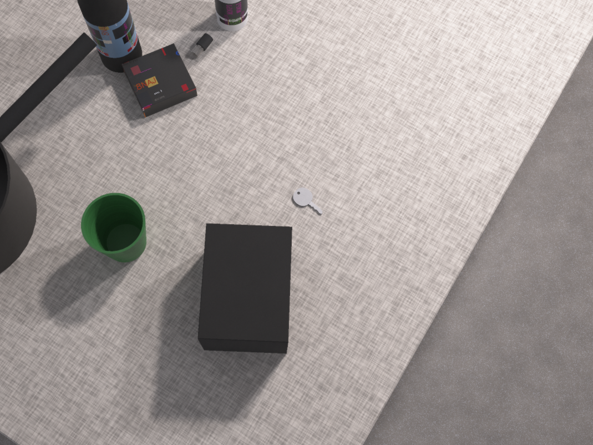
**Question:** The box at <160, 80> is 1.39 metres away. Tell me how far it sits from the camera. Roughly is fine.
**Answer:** You said it's 1.39 metres.

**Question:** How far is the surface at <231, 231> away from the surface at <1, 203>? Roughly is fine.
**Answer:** Straight line: 0.46 metres.

